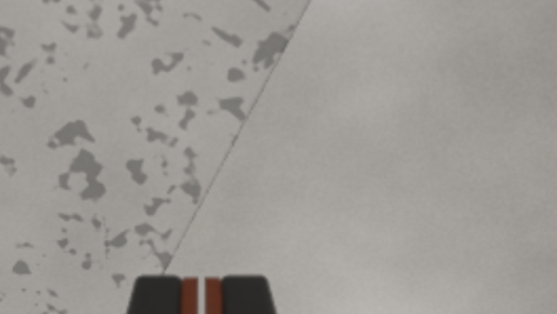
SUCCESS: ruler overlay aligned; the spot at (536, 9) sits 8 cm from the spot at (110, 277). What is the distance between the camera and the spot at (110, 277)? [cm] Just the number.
13.3

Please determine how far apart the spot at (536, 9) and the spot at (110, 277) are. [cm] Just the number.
8

